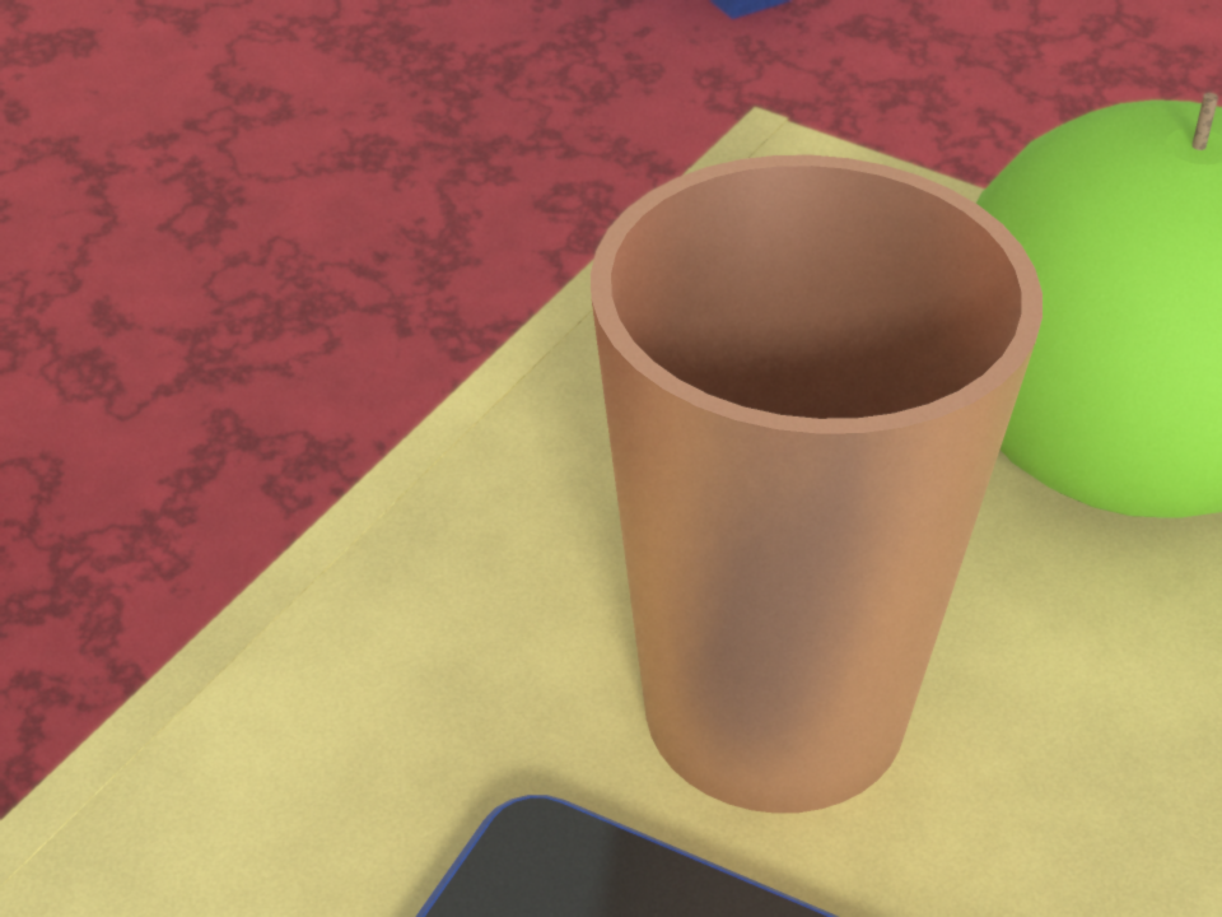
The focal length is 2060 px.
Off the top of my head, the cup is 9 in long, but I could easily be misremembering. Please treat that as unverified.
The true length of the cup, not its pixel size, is 4.2 in.
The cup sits 11.3 in from the camera.
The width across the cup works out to 2.3 in.
